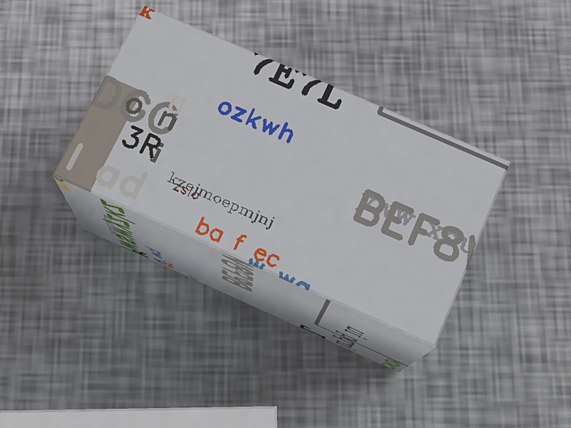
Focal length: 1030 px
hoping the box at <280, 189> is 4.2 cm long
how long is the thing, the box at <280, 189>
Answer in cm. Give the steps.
Depth ≈ 34.3 cm
Edges: (87, 109), (465, 271)
Size in pixels = √((465 − 87)² + (271 − 109)²) = 411 px
True size = depth × size in pixels ÷ focal length = 34.3 × 411 ÷ 1030 = 13.7 cm
